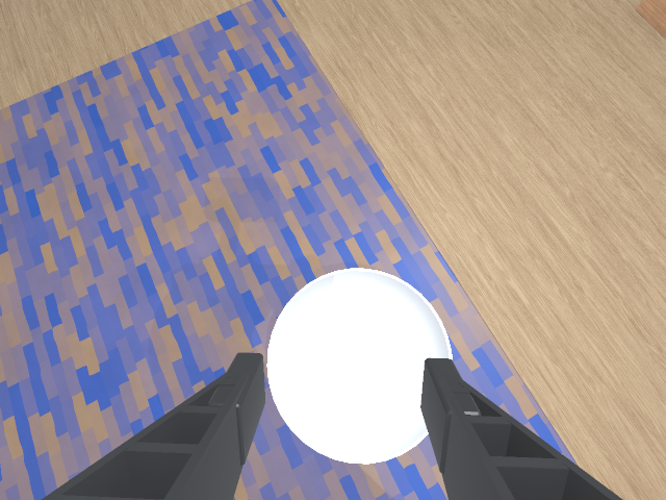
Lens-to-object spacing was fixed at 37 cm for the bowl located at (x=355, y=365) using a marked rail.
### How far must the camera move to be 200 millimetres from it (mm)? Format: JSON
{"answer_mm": 170}

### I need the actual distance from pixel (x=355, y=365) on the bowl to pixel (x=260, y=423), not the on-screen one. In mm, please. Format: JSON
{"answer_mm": 123}

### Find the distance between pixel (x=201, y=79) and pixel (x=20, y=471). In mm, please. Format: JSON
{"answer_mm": 535}

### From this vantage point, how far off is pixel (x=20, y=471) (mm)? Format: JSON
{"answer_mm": 358}

